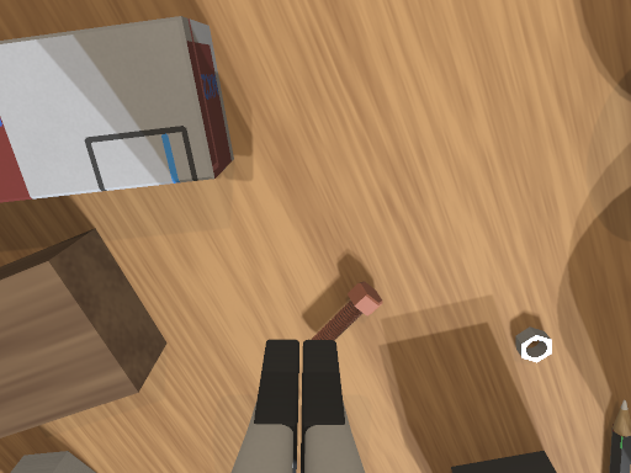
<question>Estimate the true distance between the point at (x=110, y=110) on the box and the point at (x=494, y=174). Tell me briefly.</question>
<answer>Straight line: 10.4 centimetres.</answer>
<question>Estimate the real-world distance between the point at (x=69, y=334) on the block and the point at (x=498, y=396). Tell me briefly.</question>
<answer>Approximately 14.3 centimetres.</answer>
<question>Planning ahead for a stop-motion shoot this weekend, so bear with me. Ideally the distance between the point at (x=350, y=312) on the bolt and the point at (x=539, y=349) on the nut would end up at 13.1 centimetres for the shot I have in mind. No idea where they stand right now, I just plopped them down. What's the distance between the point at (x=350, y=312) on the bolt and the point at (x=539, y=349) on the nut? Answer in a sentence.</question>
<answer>It's about 6.7 centimetres.</answer>
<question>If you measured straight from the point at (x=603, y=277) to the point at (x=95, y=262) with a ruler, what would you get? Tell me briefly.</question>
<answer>Around 15.9 centimetres, point to point.</answer>
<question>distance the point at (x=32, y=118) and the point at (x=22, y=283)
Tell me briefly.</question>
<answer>4.5 centimetres or so.</answer>
